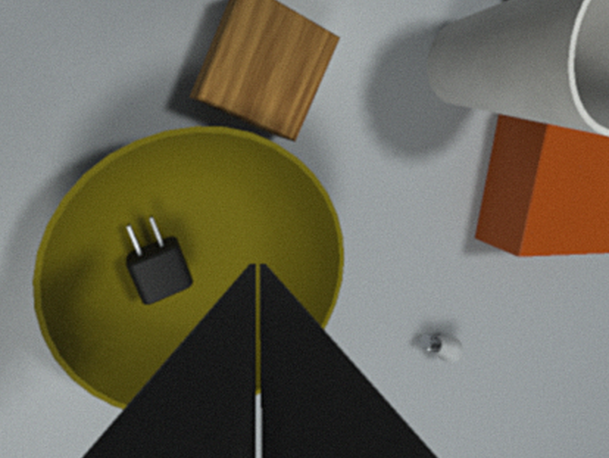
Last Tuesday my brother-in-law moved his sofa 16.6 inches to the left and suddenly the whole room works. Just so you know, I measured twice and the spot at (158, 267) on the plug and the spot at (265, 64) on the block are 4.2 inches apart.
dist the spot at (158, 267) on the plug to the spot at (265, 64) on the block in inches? 4.2 inches
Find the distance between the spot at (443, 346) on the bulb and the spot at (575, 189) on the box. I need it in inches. 5.1 inches
